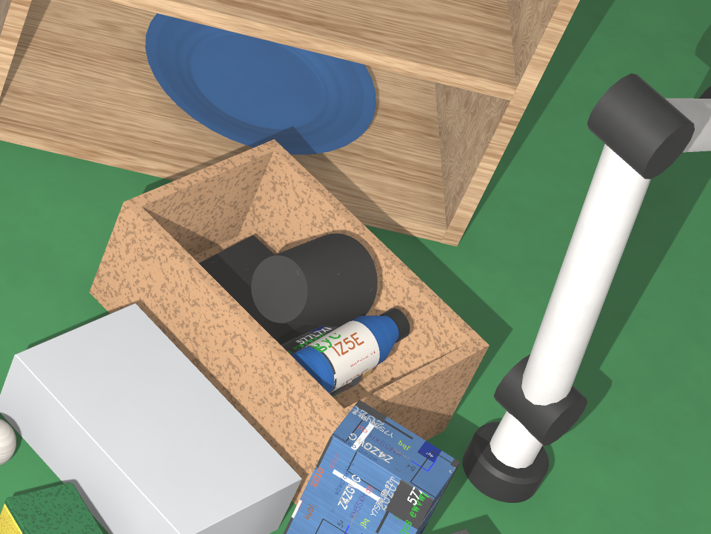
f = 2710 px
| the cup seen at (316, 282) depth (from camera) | 2.44 m |
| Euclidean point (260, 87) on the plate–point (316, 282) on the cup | 0.44 m |
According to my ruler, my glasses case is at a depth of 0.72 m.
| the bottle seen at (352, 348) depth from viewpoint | 2.45 m |
